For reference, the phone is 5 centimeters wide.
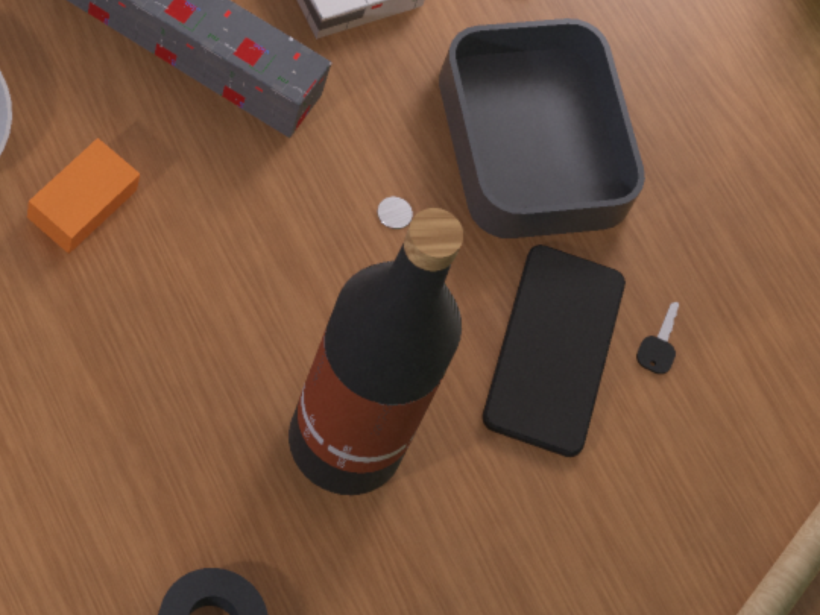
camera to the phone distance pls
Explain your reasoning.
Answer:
True size: about 5.0 cm (from the question)
Edge pixels: (504, 336), (603, 364)
Size in the image = sqrt((603 - 504)^2 + (364 - 336)^2) = 103 px
Focal length: about 2480 px
Depth = focal length * true size / size in the image = 2480 * 5.0 / 103 = 120.4 cm
